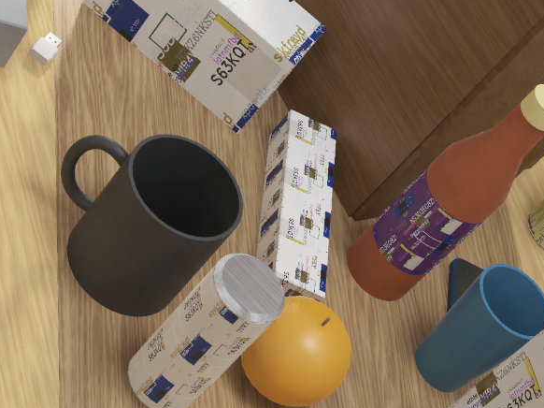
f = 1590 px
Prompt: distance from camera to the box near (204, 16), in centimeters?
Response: 126 centimetres

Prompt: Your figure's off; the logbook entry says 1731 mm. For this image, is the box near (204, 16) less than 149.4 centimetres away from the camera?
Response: no

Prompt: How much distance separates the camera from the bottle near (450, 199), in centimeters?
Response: 164.6 centimetres

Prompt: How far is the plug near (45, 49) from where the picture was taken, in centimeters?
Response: 170.2 centimetres

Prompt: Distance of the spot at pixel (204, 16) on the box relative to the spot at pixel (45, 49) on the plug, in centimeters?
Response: 17.6 centimetres

